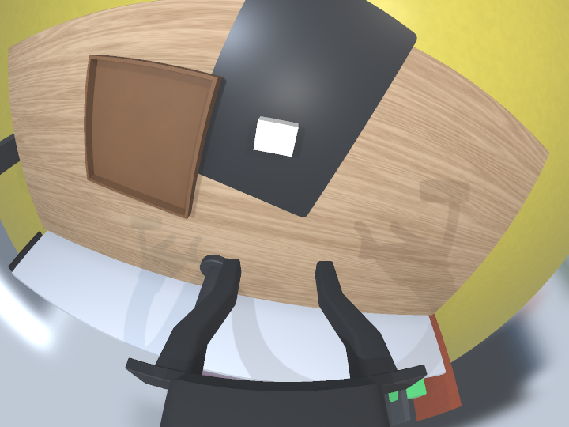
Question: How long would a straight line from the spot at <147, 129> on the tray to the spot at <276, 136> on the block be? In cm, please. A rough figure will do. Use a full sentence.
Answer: The distance from the spot at <147, 129> on the tray to the spot at <276, 136> on the block is 25 cm.

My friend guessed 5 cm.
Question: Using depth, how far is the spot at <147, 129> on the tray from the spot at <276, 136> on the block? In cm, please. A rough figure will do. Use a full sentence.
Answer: Between the spot at <147, 129> on the tray and the spot at <276, 136> on the block, the distance is 25 cm.

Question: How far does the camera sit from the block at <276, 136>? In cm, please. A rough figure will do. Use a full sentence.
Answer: In camera coordinates, the block at <276, 136> has a depth of 36 cm.

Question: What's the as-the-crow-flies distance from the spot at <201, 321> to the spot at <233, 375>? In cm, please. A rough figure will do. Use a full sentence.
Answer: The Euclidean distance from the spot at <201, 321> to the spot at <233, 375> measures 53 cm.

